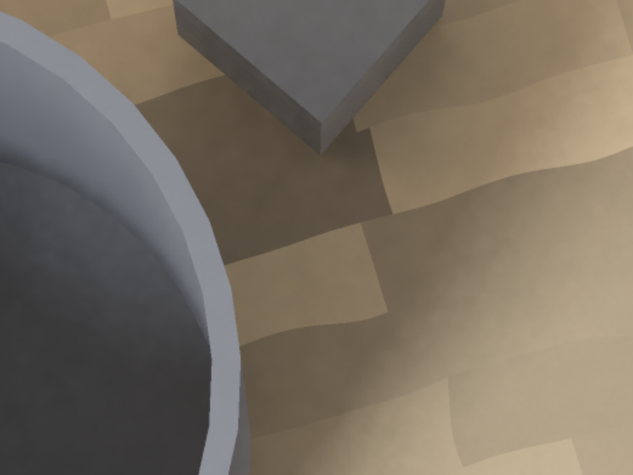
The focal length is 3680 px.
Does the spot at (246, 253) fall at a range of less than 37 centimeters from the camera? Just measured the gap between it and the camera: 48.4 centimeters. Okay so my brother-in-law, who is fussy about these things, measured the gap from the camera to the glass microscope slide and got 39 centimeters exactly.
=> no
